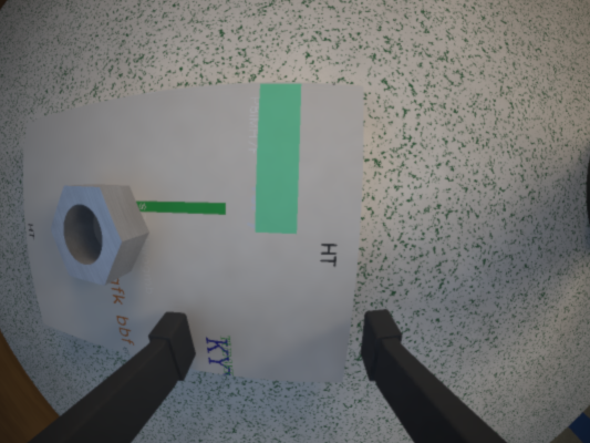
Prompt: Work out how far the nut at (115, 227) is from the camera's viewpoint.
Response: roughly 85 mm

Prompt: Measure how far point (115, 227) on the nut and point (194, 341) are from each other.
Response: roughly 62 mm

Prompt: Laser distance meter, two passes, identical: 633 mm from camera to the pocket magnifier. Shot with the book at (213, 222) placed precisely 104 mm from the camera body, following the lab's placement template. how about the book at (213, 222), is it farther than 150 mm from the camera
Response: no

